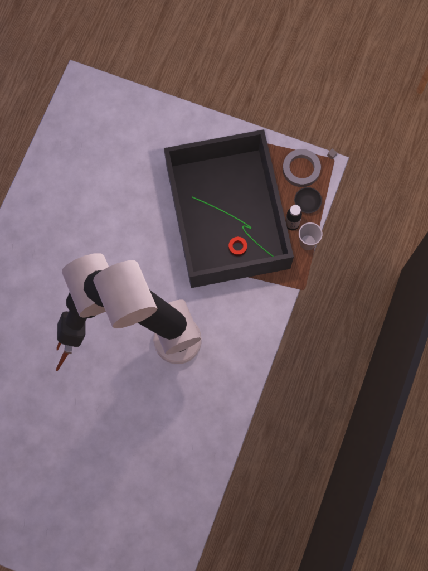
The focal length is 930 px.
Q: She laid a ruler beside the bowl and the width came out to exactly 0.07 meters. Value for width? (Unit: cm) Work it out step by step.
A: True size ~ 7.0 cm (your figure)
So the width is 7.0 cm.
